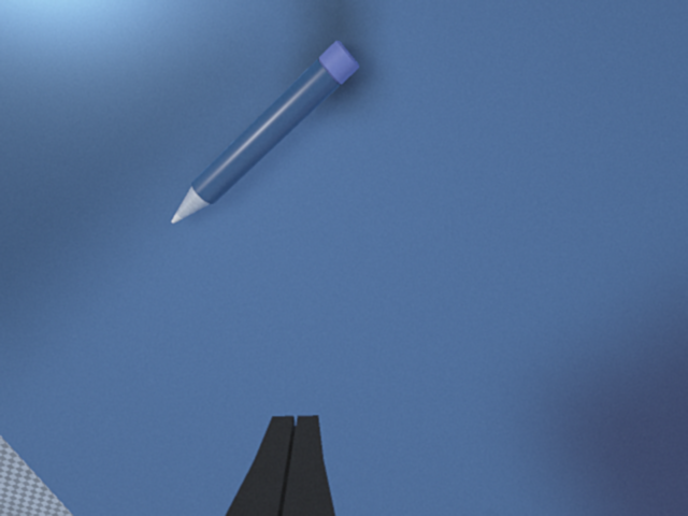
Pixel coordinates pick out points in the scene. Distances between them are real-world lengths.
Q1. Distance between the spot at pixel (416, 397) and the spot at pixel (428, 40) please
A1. 9.3 inches

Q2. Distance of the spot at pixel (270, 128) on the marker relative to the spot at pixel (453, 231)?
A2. 4.9 inches

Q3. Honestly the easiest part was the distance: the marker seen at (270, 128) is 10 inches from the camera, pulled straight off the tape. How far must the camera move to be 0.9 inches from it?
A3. 9.1 inches

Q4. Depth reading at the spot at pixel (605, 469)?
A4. 15.1 inches

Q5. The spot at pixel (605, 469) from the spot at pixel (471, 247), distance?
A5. 8.9 inches

